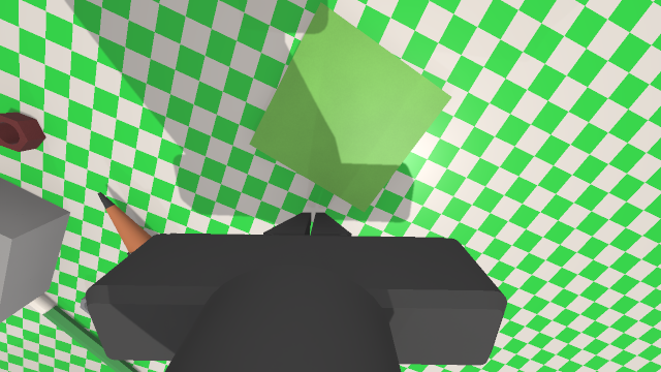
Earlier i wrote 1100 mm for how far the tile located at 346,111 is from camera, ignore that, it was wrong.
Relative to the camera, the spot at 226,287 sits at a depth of 70 mm.
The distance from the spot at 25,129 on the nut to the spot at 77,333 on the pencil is 170 mm.
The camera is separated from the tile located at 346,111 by 141 mm.
